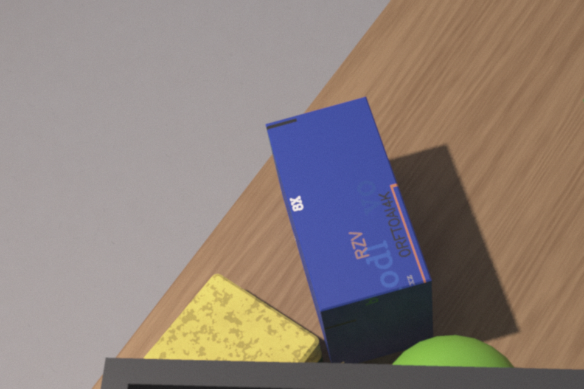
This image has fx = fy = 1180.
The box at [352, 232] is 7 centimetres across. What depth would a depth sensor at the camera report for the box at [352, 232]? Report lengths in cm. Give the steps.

True size = 7.0 cm (your figure)
Endpoints: (297, 247), (408, 215)
Apparent size = √((408 − 297)² + (247 − 215)²) = 116 px
Depth = focal length × true size ÷ apparent size = 1180 × 7.0 ÷ 116 = 71.2 cm
